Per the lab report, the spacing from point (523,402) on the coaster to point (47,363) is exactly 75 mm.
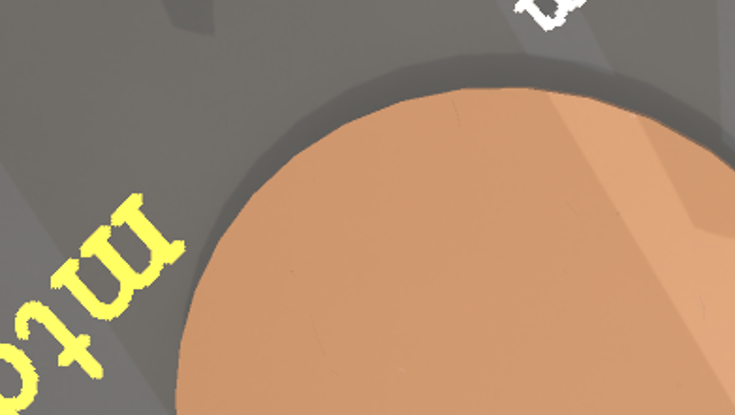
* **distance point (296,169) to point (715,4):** 60 mm.
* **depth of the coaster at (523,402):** 160 mm.
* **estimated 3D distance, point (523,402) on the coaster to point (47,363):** 75 mm.
